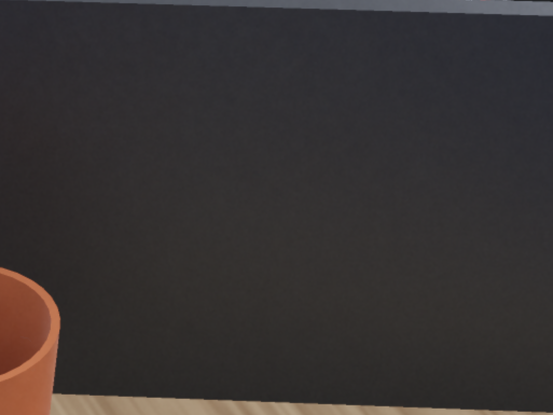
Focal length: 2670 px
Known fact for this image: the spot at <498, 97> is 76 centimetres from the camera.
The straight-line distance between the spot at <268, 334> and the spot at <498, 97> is 10.7 centimetres.
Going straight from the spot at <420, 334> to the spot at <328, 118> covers 8.1 centimetres.
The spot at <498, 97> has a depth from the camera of 76 centimetres.
